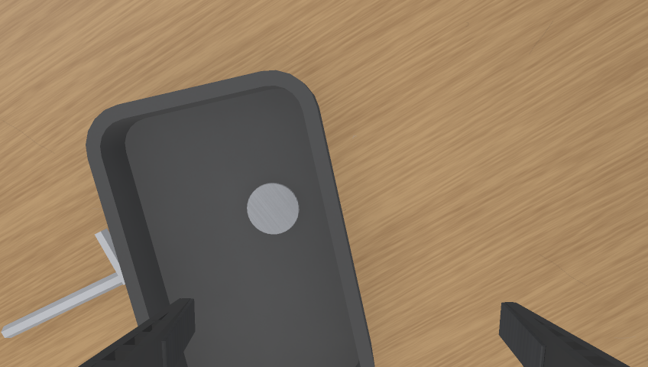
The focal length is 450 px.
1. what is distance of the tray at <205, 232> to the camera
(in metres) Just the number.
0.2
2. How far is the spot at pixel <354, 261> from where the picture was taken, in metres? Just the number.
0.203
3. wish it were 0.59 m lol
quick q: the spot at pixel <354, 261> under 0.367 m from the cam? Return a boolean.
True
